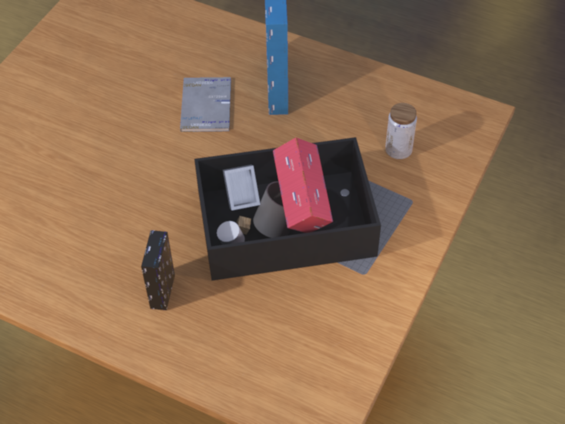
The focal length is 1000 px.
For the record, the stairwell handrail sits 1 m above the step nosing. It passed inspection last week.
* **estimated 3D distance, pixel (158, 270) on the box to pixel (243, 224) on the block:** 0.29 m
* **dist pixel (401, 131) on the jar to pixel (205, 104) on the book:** 0.52 m
